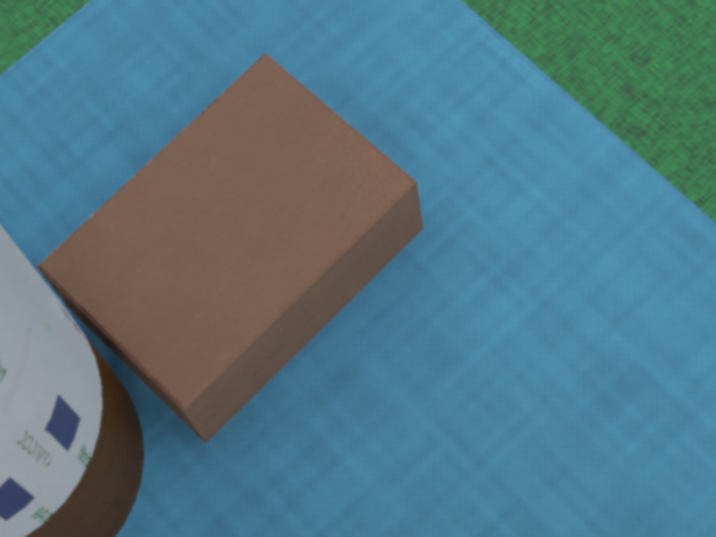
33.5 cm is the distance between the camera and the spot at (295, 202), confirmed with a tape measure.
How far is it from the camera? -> 33.5 cm
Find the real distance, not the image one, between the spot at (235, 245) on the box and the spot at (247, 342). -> 2.1 cm
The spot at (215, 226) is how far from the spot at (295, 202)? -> 1.8 cm
